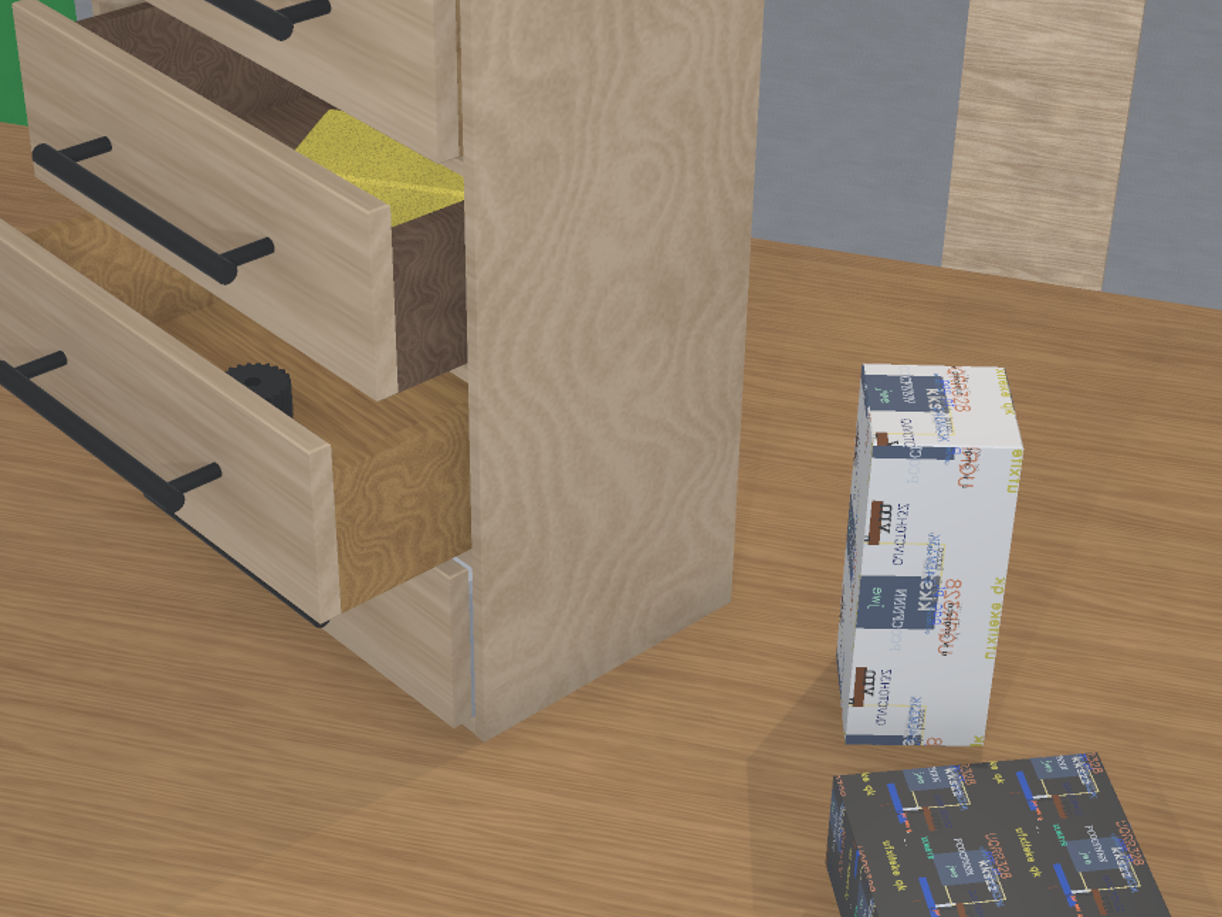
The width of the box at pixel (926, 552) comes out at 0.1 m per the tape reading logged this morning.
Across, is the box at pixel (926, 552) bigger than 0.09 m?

Yes.

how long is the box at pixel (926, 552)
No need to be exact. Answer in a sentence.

The true length of the box at pixel (926, 552), not its pixel size, is 0.25 m.

